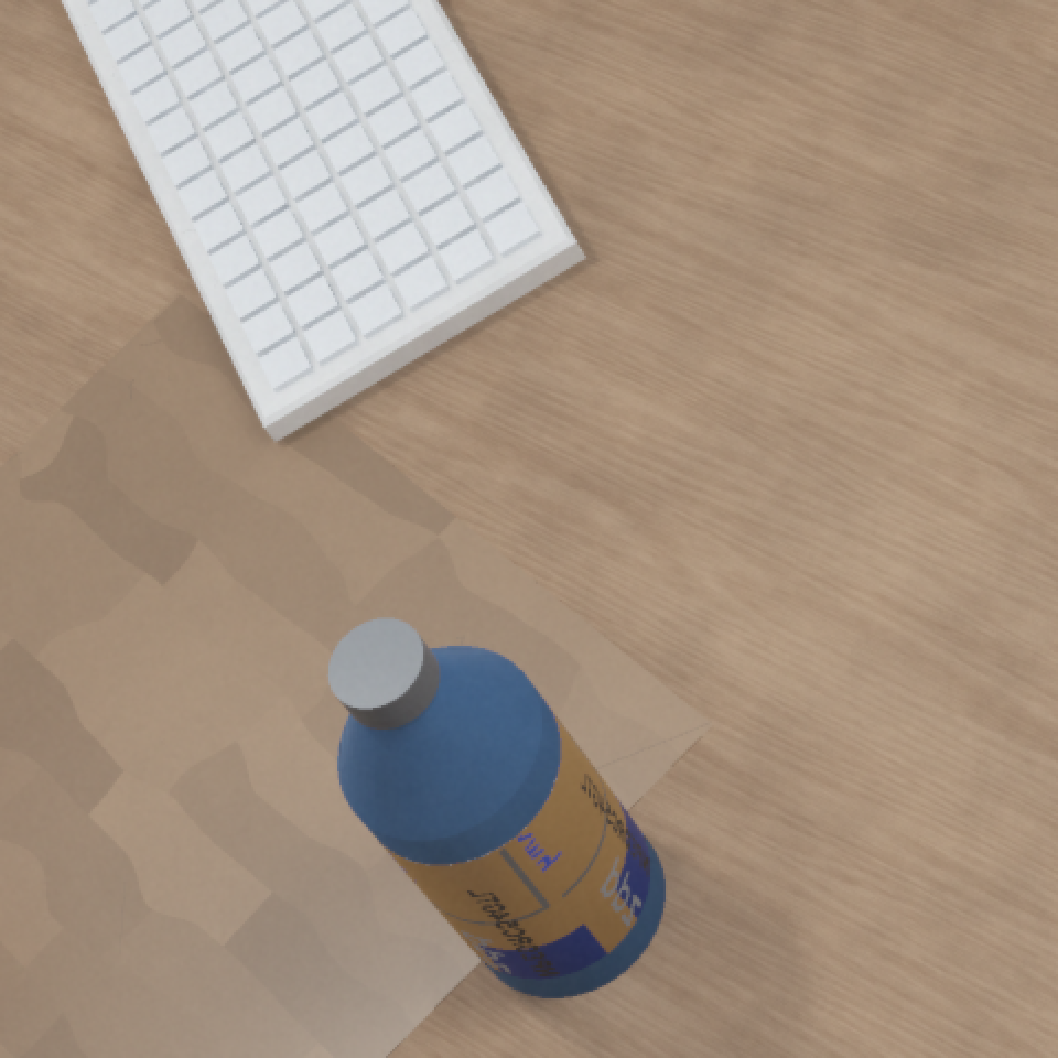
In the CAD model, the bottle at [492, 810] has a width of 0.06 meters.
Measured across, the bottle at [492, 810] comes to 0.06 meters.
